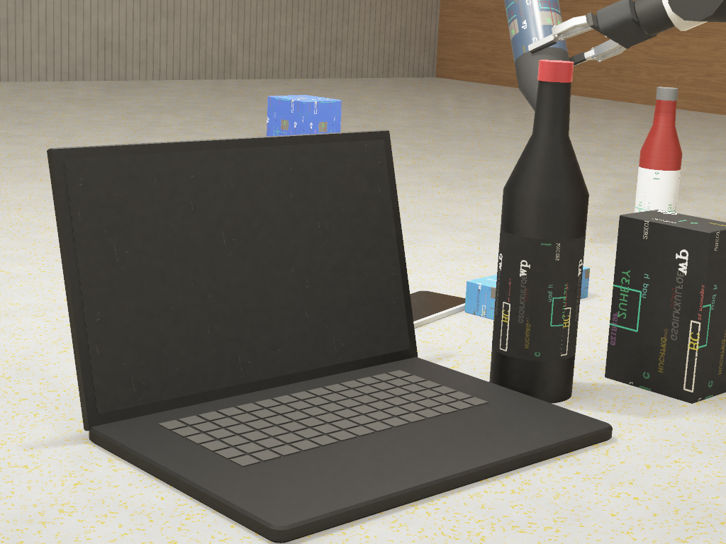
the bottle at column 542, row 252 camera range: 113.8 centimeters
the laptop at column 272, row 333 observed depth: 114.1 centimeters
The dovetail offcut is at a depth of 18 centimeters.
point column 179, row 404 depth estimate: 107.4 centimeters
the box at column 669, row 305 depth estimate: 119.4 centimeters
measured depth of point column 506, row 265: 115.9 centimeters
